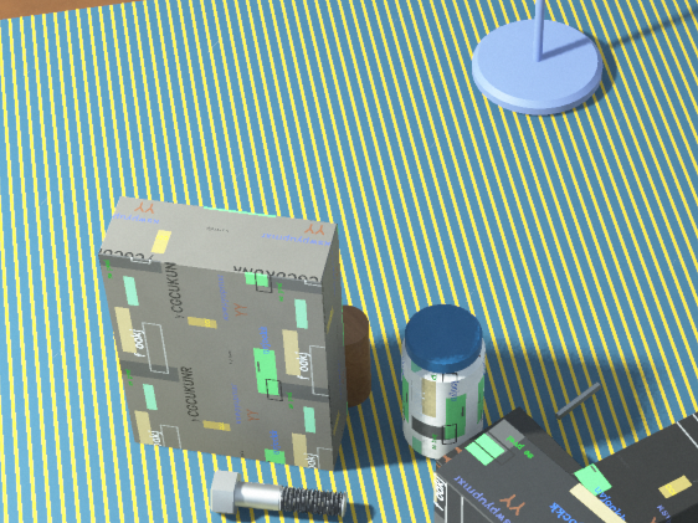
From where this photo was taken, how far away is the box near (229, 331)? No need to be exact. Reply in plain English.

The depth is 1.4 m.

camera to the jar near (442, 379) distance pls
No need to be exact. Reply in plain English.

Roughly 1.4 m from the viewpoint.

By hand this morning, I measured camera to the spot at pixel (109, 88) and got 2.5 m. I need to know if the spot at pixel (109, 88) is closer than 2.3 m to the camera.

no

